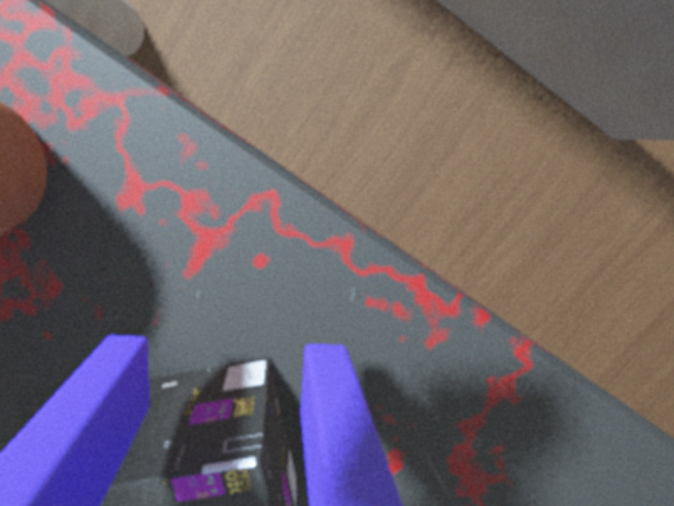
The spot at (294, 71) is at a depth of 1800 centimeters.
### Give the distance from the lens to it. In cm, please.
I think there's been a mix-up: it looks like 94.4 centimeters, not 1800 centimeters.

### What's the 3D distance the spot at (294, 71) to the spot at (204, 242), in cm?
79.3 centimeters

